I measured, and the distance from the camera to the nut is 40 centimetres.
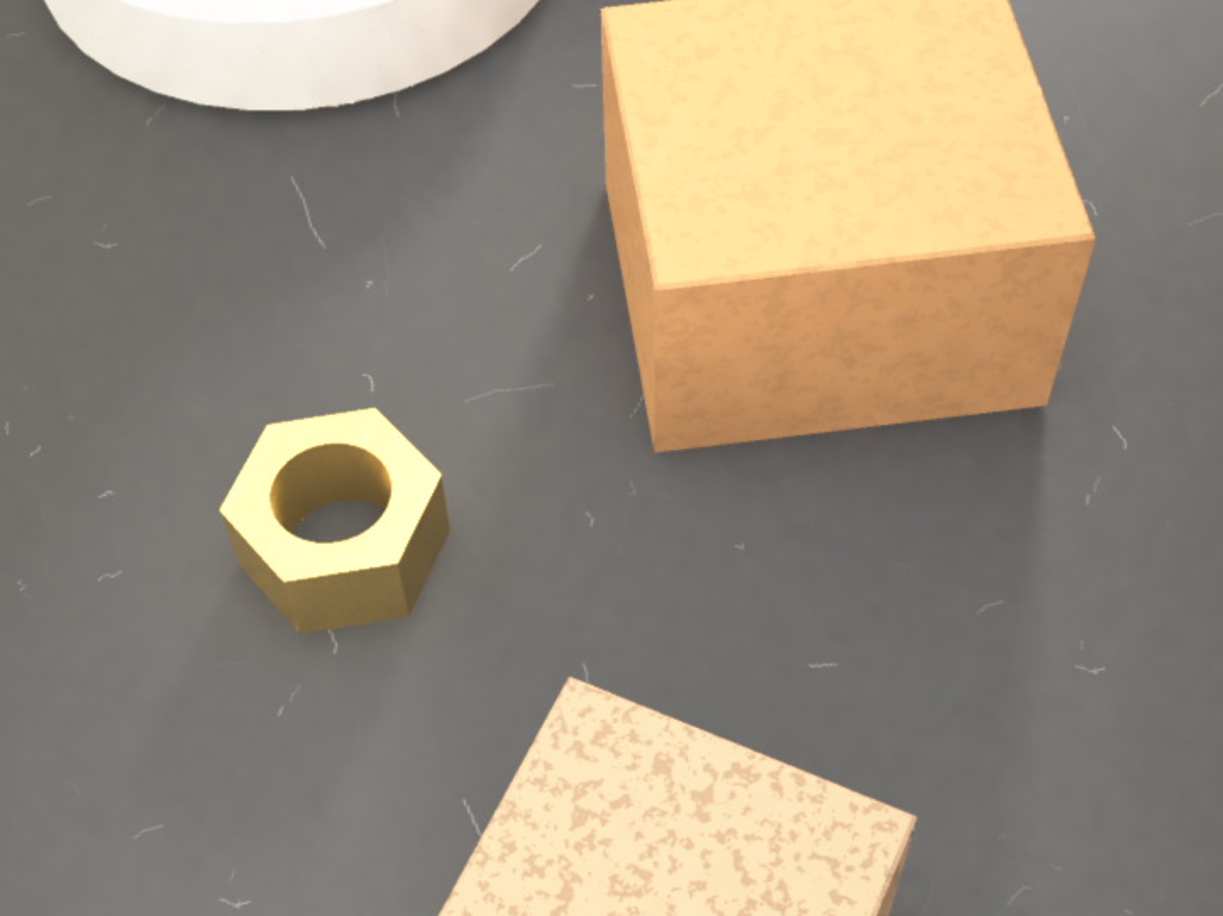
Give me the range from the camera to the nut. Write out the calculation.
Depth = 40.0 cm (from the question)
So the depth is 40.0 cm.
